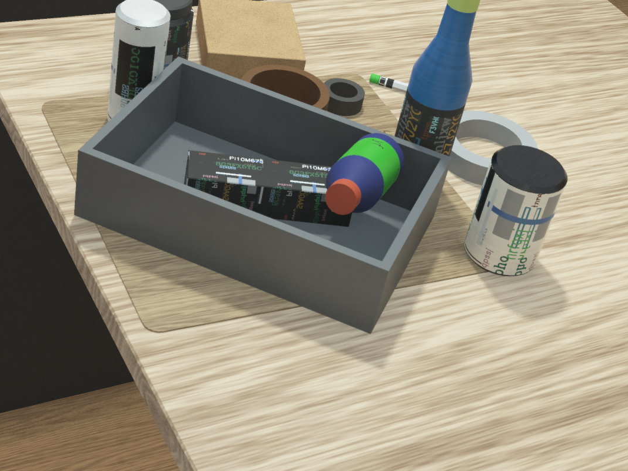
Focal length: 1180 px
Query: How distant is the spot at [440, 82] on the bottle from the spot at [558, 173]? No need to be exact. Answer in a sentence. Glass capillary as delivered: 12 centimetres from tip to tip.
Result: I get 14 centimetres.
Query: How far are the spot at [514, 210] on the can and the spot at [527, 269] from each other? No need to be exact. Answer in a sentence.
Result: It's about 8 centimetres.
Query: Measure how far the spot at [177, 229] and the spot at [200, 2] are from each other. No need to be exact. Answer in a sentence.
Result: It comes to 42 centimetres.
